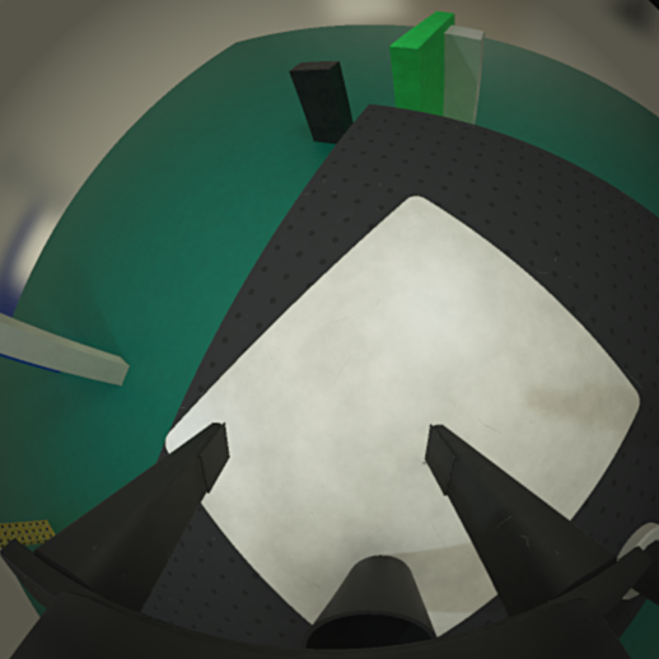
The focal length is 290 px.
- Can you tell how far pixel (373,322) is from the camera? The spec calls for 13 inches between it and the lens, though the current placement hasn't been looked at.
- ~10.2 inches
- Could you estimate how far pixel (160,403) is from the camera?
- ~49.8 inches
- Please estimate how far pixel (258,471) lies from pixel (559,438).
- ~10.9 inches
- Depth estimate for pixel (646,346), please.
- ~7.2 inches
